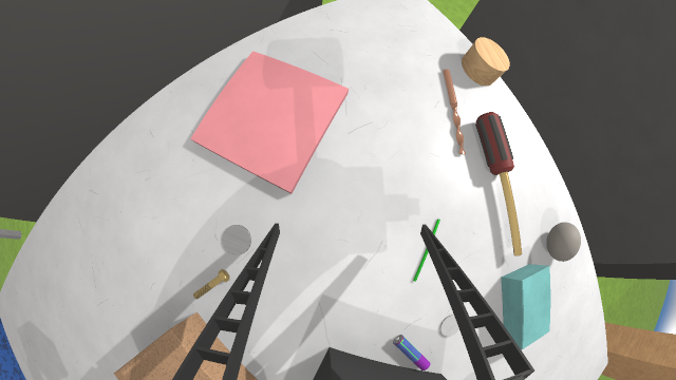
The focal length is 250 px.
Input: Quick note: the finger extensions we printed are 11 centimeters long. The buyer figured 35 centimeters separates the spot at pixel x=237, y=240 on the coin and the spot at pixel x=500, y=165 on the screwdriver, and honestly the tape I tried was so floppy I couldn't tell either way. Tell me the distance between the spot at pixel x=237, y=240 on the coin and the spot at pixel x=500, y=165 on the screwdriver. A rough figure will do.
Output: Around 24 centimeters, point to point.
